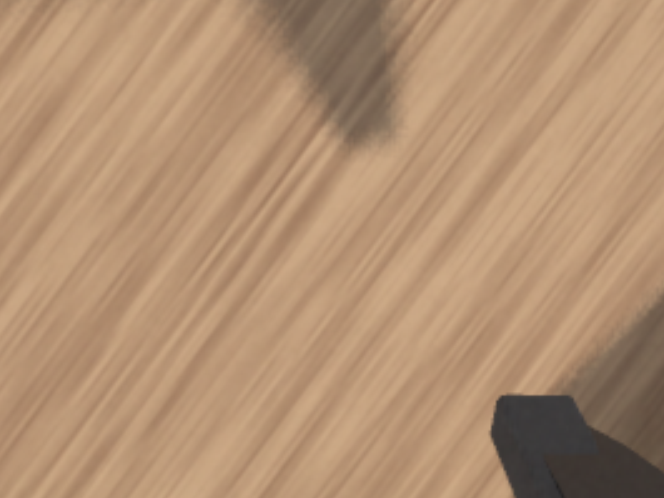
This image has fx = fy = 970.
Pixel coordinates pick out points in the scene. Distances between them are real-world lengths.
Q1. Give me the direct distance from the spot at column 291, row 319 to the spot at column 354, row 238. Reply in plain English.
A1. It's about 17 millimetres.

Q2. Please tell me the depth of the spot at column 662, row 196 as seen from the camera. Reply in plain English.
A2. Approximately 177 millimetres.

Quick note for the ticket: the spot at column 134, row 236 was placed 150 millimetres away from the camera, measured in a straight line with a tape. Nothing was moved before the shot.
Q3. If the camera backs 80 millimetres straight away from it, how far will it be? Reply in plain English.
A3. That comes to 230 millimetres.

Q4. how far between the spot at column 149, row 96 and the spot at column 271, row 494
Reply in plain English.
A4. 69 millimetres

